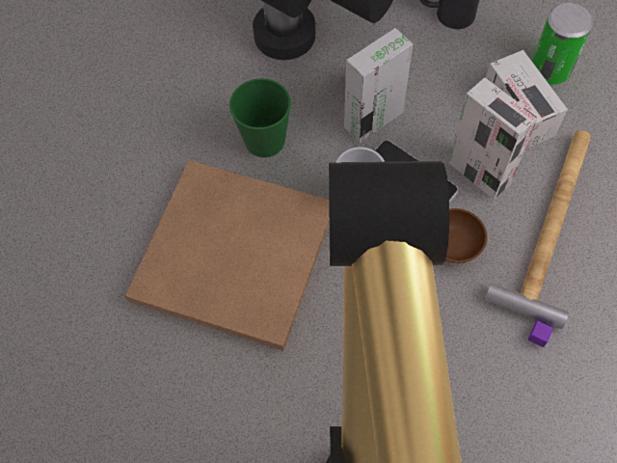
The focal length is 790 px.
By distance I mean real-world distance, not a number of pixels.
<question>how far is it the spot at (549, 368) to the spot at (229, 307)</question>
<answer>About 17.3 inches apart.</answer>
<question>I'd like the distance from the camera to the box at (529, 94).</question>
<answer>It's about 46.1 inches away.</answer>
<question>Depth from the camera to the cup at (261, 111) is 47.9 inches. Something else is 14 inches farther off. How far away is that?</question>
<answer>It works out to 61.9 inches.</answer>
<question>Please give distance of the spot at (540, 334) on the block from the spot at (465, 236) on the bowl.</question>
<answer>7 inches</answer>
